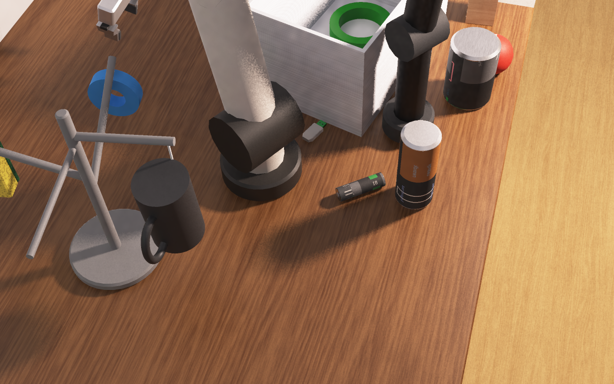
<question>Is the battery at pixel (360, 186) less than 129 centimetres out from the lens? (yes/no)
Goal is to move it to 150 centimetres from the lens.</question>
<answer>yes</answer>
